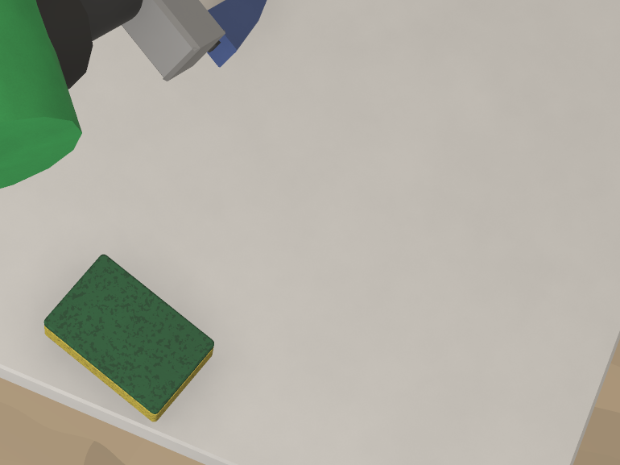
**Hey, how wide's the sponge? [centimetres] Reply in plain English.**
roughly 6 cm

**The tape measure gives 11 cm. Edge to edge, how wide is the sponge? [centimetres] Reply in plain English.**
11 cm

